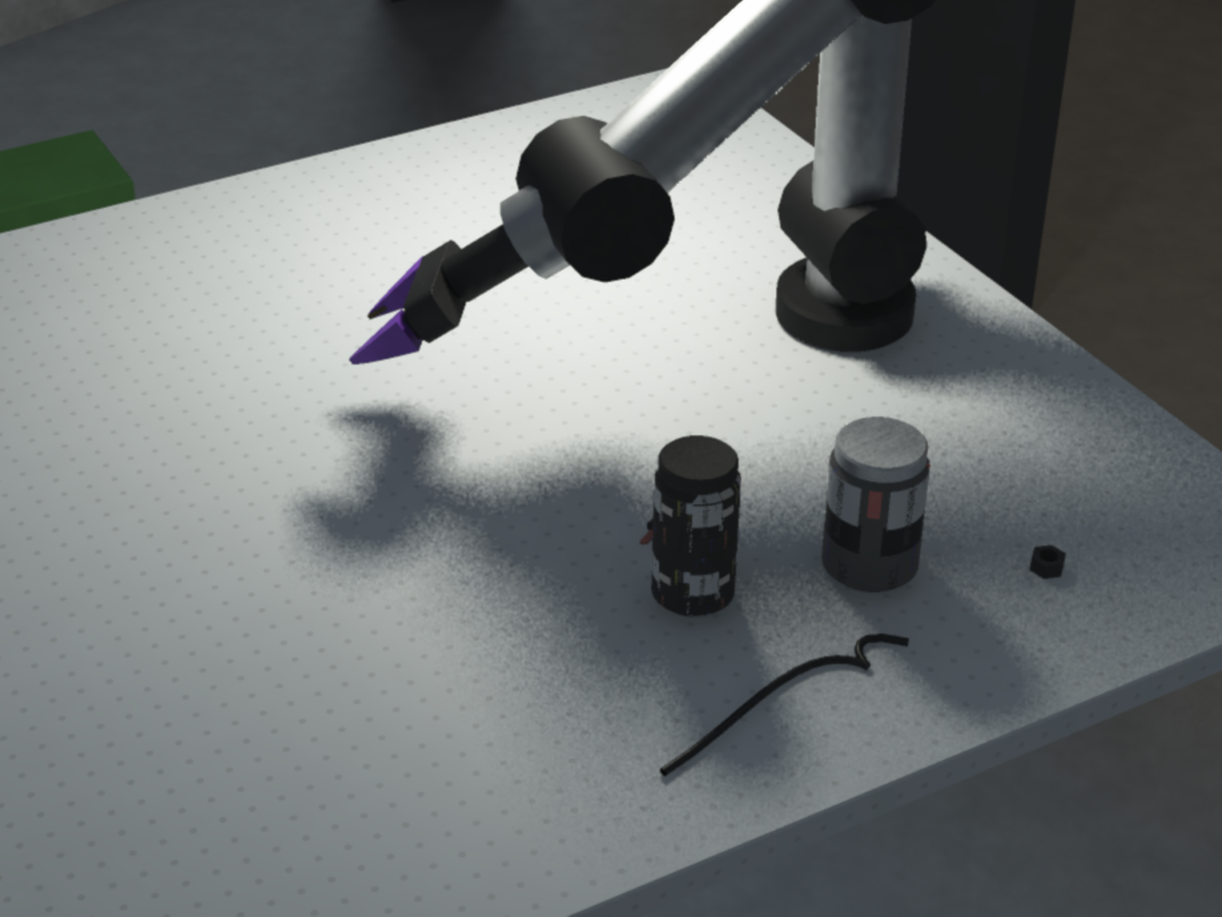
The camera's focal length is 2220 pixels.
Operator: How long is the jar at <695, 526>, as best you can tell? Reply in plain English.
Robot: close to 0.14 m
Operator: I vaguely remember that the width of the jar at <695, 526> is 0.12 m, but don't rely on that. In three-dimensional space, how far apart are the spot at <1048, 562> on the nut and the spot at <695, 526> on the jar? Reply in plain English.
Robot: About 0.31 m.
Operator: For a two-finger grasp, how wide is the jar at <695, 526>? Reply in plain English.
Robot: Maybe 0.06 m.
